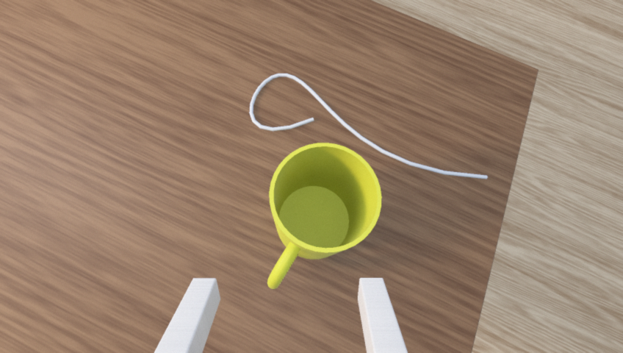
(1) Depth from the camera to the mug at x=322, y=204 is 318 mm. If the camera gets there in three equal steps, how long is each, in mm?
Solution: That would be 106 mm.
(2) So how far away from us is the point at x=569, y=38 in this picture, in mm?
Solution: 1450 mm from the camera.
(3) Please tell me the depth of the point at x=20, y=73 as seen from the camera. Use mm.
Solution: The camera is 346 mm from the point at x=20, y=73.
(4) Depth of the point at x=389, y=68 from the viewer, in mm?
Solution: The depth is 389 mm.
